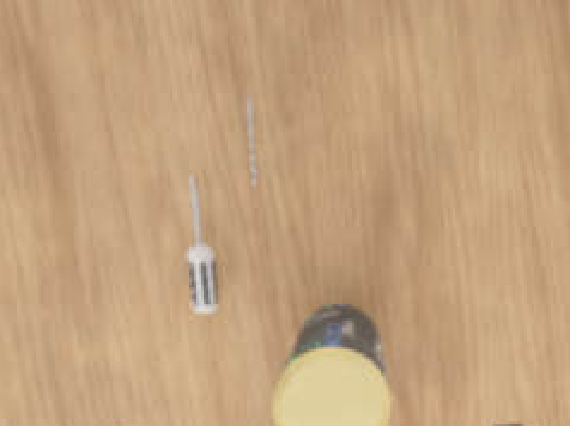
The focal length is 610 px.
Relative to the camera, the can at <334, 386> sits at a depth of 26 centimetres.
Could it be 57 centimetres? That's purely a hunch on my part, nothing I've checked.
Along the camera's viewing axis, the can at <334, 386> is 26 centimetres out.
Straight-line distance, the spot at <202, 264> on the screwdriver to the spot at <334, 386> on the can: 15 centimetres.
